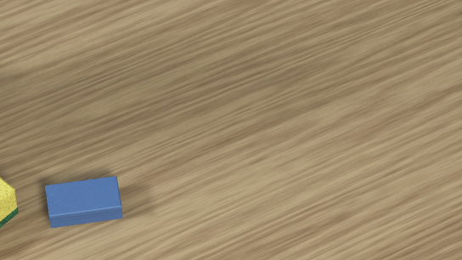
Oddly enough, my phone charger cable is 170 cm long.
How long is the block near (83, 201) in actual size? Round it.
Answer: ~5 cm
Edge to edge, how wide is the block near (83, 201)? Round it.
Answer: ~3 cm
